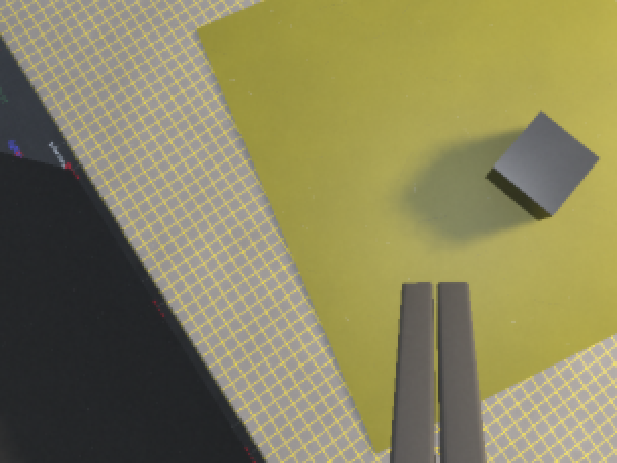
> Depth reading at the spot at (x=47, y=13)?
17.3 inches
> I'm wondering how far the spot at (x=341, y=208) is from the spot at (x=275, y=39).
5 inches
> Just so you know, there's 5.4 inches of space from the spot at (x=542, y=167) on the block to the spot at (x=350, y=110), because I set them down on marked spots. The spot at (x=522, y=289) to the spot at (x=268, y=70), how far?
8.9 inches
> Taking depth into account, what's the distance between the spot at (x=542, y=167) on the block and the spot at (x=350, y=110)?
5.4 inches
